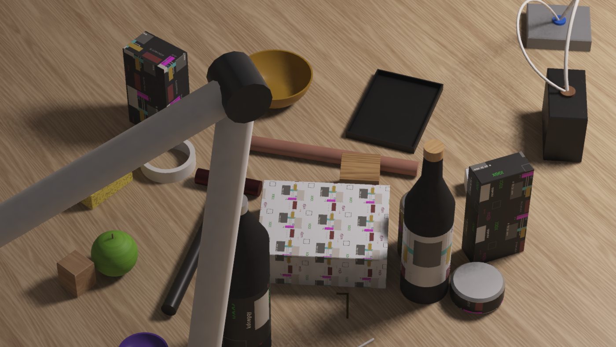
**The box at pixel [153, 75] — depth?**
286 centimetres

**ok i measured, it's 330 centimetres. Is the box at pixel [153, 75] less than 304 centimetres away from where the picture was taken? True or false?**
false

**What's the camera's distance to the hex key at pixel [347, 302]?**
309 centimetres

